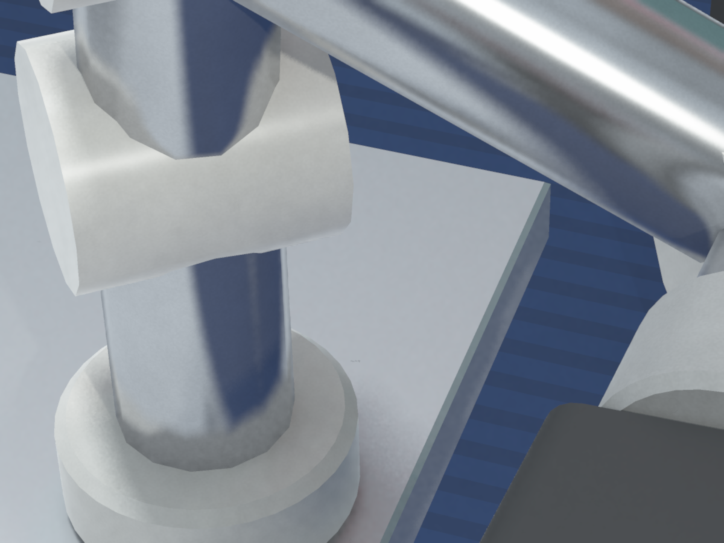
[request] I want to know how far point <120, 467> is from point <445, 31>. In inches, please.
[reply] 8.5
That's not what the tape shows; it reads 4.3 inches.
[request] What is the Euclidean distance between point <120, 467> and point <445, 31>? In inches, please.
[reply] 4.3
